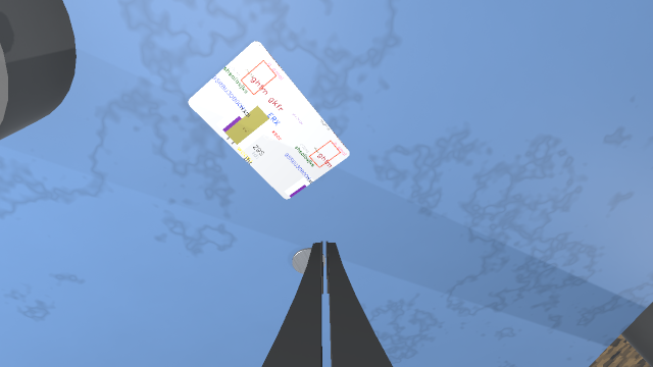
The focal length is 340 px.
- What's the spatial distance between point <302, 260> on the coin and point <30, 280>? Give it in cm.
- Approximately 19.8 cm.
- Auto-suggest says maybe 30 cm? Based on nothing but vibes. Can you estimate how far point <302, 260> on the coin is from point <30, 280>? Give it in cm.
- Approximately 19.8 cm.
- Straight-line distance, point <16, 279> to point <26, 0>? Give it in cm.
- Approximately 20.5 cm.
